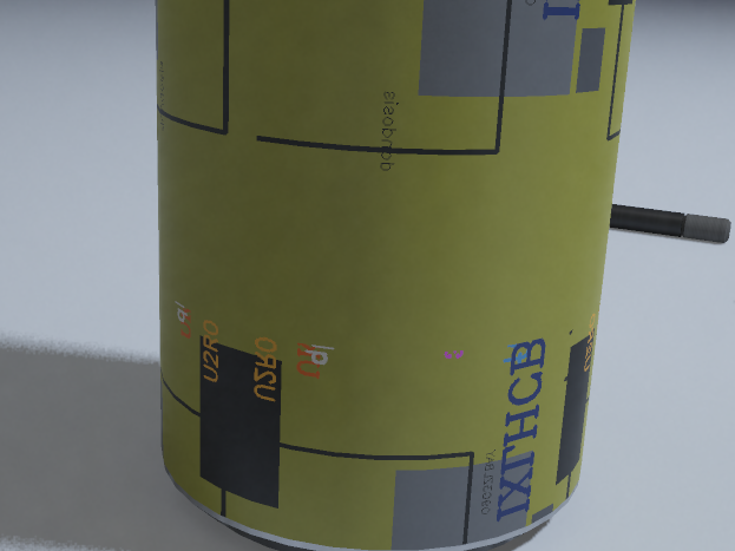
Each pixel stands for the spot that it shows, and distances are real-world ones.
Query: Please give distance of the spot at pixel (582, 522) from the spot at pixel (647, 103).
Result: roughly 20.3 in
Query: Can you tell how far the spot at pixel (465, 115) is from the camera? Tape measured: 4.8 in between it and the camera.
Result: 4.8 in
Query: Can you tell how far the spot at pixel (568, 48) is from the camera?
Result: roughly 4.9 in
